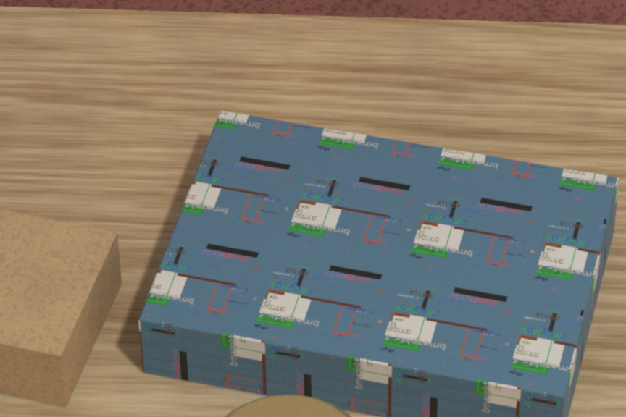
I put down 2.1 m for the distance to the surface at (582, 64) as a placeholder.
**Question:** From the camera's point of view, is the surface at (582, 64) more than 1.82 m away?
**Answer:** nope

